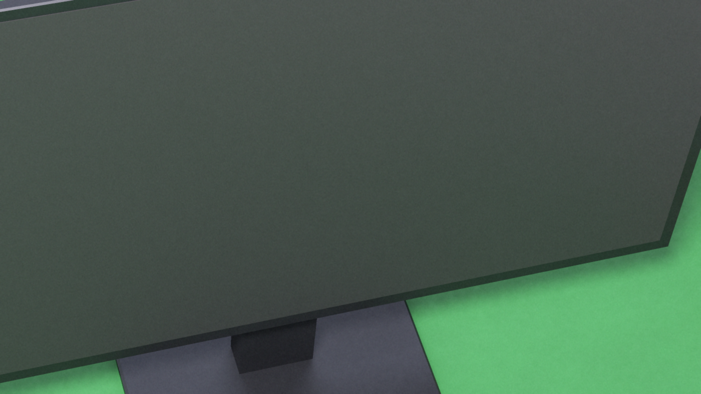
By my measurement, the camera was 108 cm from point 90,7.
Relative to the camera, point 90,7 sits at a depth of 108 cm.
